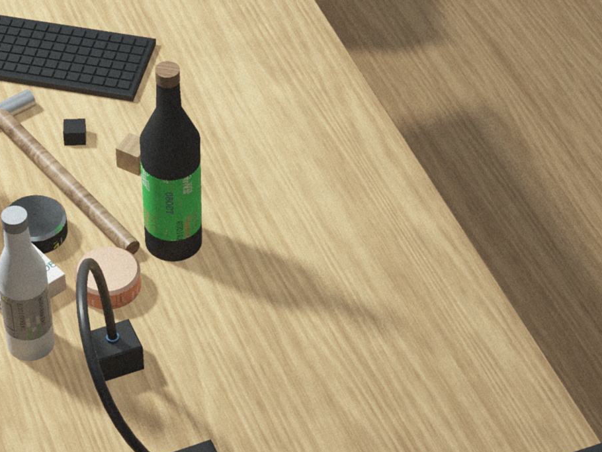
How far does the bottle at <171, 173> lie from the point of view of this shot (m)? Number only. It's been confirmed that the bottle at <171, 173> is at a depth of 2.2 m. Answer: 2.2
